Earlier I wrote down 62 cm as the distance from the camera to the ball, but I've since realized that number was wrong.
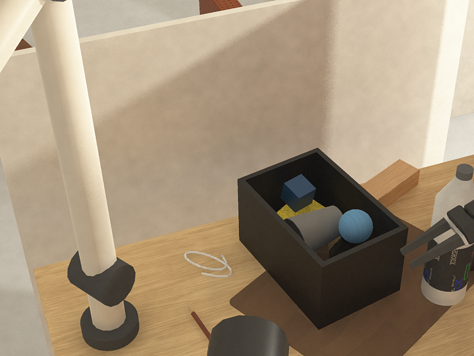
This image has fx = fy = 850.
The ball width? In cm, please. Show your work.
Distance ≈ 165.3 cm
Endpoints: (338, 226), (372, 226)
Size in pixels = 372 − 338 = 34 px
Physical size = distance × size in pixels ÷ focal length = 165.3 × 34 ÷ 850 = 6.6 cm
